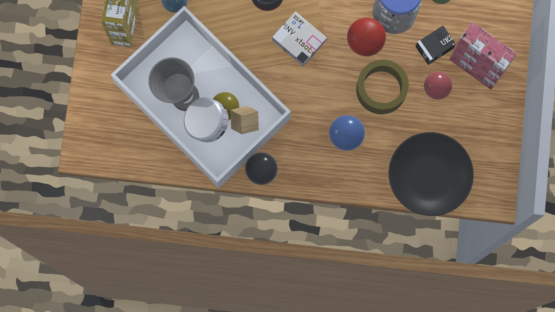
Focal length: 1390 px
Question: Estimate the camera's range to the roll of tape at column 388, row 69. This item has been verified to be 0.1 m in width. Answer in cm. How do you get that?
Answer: True size = 10.0 cm (as stated)
Endpoints: (358, 78), (406, 95)
Size in the image = √((406 − 358)² + (95 − 78)²) = 51 px
Depth = focal length × true size / size in the image = 1390 × 10.0 / 51 = 272.5 cm
